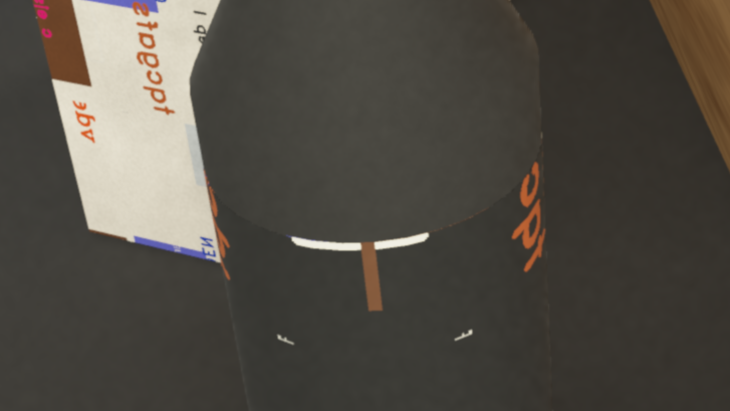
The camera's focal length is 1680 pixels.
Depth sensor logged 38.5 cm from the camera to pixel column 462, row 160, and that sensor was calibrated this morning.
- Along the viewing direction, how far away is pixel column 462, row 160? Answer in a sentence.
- The range from the camera to pixel column 462, row 160 is 38.5 cm.
